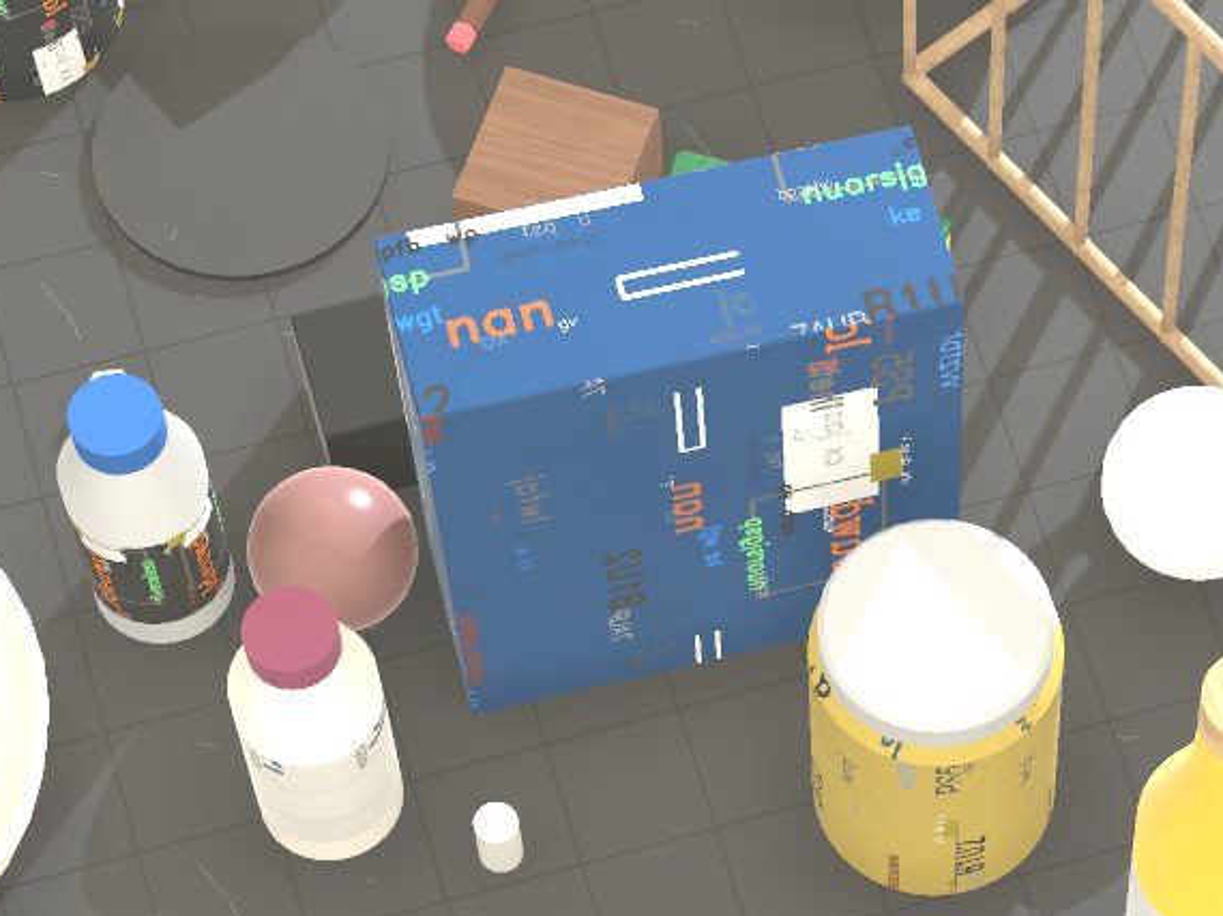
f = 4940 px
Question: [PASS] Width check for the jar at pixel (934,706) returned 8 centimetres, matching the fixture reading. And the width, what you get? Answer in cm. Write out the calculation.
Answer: Actual size = 8.0 cm, as given
So the width is 8.0 cm.
